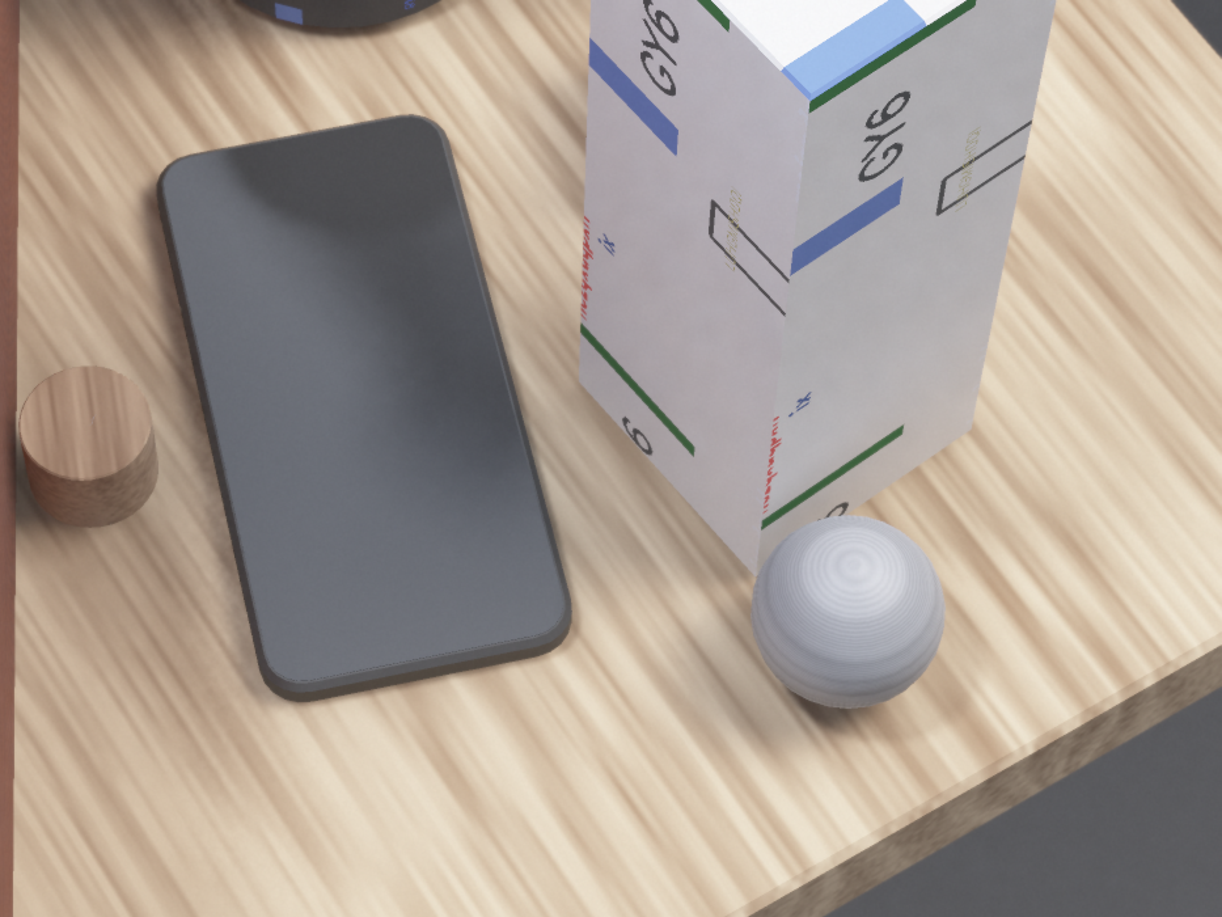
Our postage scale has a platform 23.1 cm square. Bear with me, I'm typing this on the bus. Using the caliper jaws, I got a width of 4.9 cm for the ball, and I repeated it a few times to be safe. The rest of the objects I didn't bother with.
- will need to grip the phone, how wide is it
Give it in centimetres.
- around 8.5 cm
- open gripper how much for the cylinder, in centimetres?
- around 3.5 cm
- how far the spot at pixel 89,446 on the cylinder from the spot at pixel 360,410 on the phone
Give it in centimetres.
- around 7.6 cm
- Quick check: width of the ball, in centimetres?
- 4.9 cm
